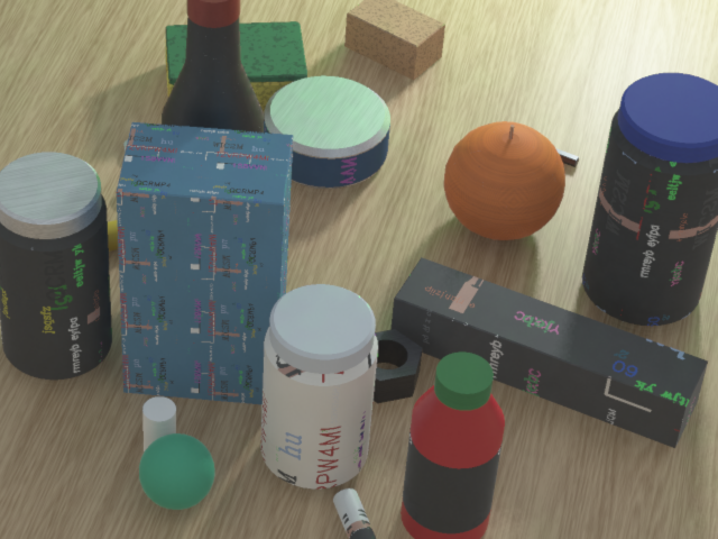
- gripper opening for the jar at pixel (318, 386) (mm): 61
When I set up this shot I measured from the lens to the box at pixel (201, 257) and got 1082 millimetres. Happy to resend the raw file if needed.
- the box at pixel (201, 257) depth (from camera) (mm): 1082
